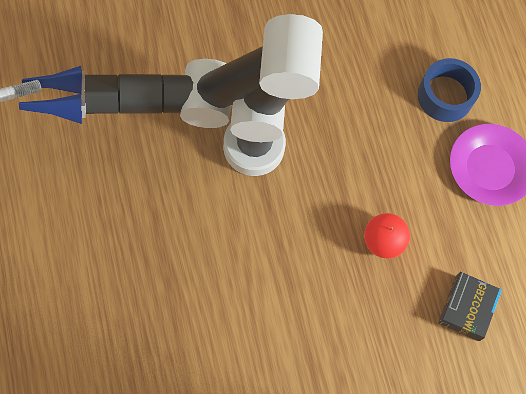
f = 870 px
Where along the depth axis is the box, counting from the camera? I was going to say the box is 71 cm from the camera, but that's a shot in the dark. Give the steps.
True size ≈ 7.4 cm
Opposite edges: (447, 298), (492, 315)
Size in pixels = √((492 - 447)² + (315 - 298)²) = 48 px
Distance = focal length · true size / size in pixels = 870 · 7.4 / 48 = 134.1 cm
